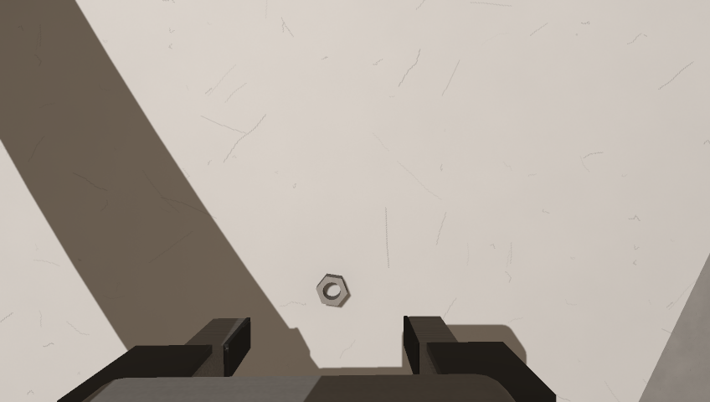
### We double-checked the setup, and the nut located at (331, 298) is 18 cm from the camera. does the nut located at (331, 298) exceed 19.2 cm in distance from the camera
No.

